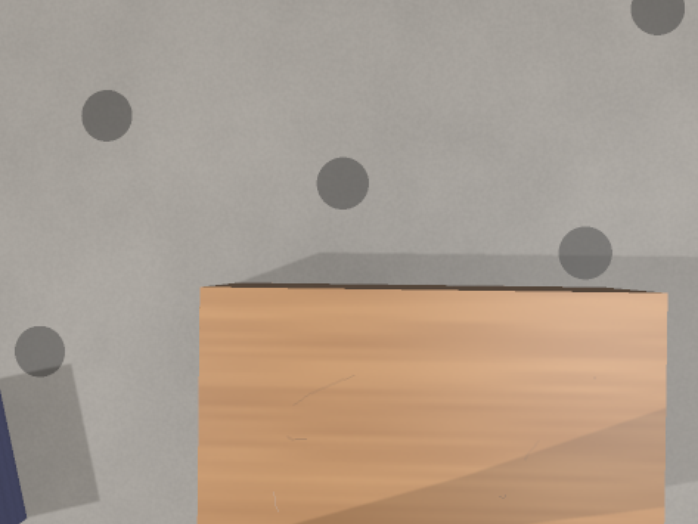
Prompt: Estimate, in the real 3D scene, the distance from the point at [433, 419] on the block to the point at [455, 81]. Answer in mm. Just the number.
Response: 72

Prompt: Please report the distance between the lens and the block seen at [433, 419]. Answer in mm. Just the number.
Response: 123

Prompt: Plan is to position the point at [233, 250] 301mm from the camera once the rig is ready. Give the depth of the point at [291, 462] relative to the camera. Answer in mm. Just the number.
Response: 123

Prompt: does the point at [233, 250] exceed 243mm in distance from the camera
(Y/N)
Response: N

